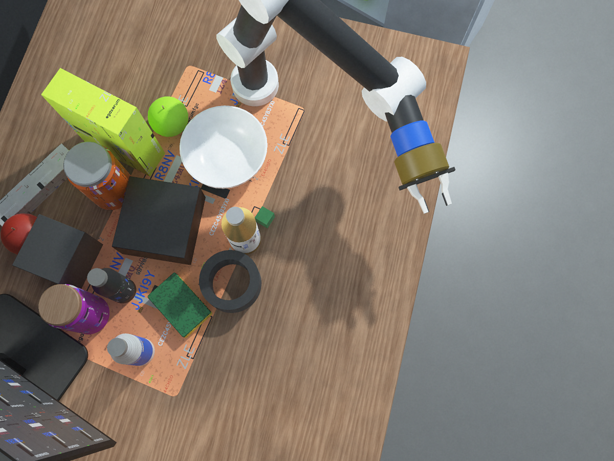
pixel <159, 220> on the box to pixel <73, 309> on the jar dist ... 22 centimeters
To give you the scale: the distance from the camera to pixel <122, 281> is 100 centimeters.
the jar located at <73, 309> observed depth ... 93 centimeters
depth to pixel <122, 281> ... 100 centimeters
